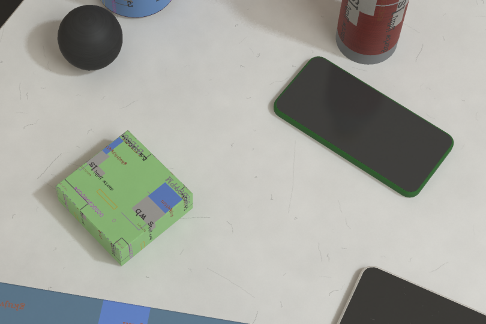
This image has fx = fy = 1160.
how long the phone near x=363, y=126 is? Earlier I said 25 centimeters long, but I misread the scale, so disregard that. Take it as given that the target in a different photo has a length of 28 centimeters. 15 centimeters
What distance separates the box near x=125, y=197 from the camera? 94 centimeters
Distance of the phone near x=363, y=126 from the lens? 99 centimeters
